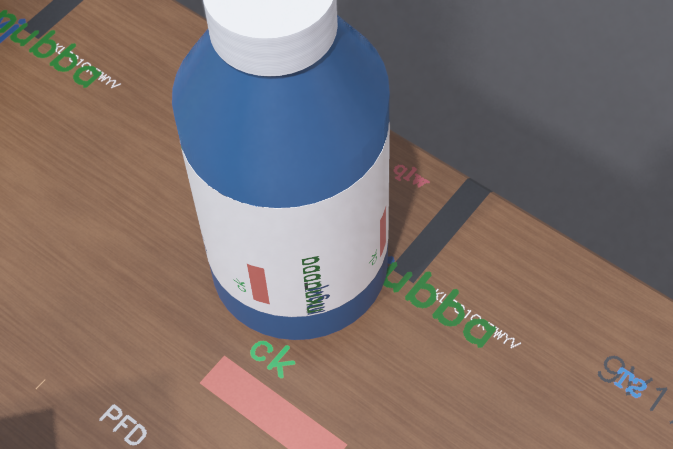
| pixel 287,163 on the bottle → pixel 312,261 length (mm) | 44 |
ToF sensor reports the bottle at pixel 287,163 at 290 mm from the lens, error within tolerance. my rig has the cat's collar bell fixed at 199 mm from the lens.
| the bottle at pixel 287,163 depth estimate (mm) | 290 |
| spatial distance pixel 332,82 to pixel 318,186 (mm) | 27 |
